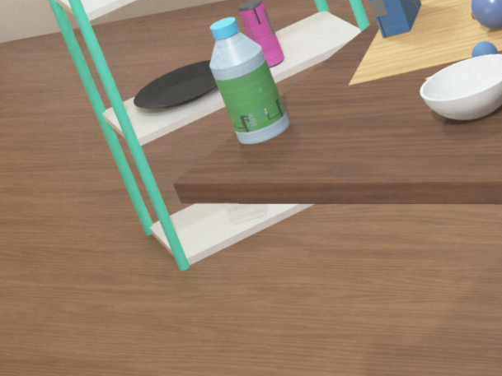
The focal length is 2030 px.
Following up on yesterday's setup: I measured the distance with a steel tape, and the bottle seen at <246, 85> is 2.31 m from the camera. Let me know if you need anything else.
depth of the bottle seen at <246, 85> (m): 2.31
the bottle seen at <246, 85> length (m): 0.15
